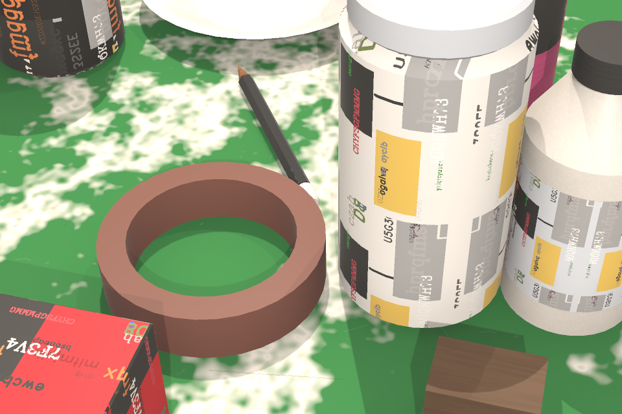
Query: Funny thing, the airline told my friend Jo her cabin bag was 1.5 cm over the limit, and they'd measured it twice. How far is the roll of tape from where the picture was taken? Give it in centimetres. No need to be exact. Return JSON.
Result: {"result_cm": 42}
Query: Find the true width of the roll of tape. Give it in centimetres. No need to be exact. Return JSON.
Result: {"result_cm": 10}
